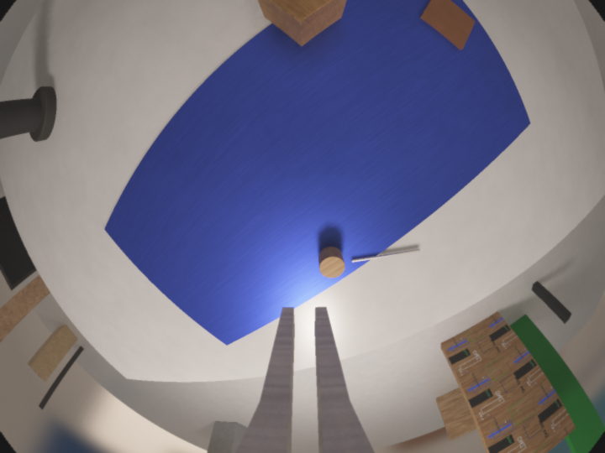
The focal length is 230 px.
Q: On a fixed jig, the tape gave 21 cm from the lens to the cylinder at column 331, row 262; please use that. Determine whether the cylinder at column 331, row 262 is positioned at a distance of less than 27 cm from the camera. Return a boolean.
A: True
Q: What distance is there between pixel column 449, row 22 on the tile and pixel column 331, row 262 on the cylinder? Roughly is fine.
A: 28 cm
